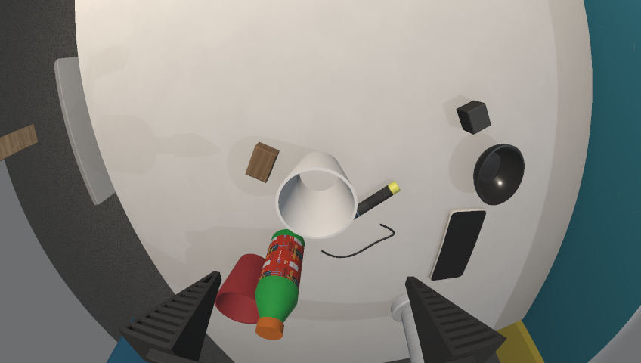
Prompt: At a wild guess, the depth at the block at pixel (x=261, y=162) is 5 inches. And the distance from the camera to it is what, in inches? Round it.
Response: 12 inches

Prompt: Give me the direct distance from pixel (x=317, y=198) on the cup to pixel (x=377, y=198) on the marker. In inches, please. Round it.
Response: 3 inches

